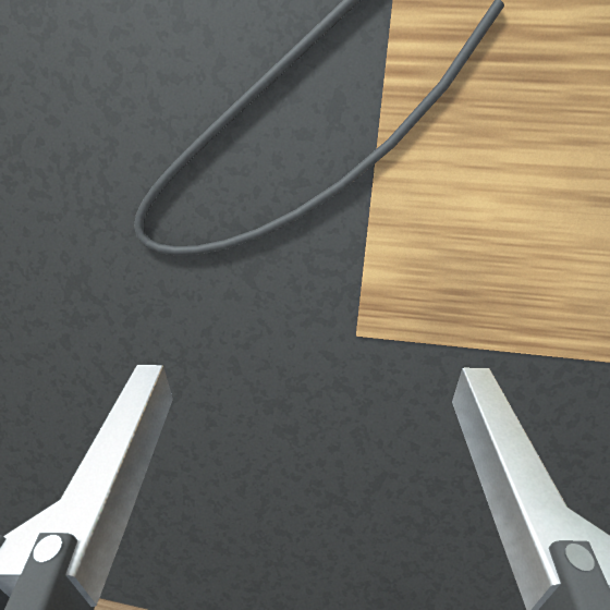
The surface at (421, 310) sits 221 millimetres from the camera.
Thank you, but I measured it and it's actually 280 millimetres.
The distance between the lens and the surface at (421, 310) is 280 millimetres.
